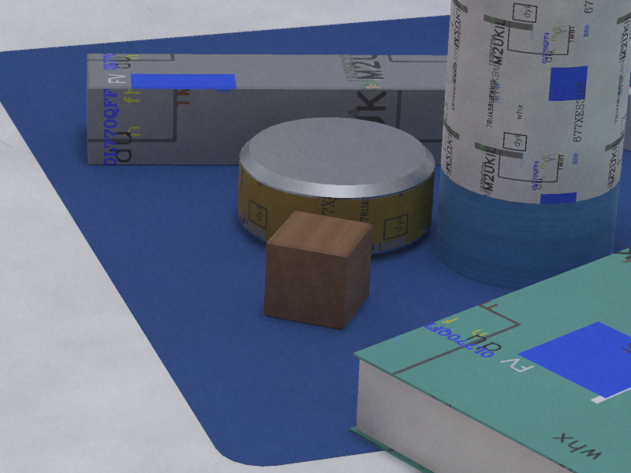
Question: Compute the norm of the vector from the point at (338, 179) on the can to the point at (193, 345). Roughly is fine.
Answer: 0.11m

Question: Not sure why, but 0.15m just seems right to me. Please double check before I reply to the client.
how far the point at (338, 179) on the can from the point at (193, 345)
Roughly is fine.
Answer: 0.11m

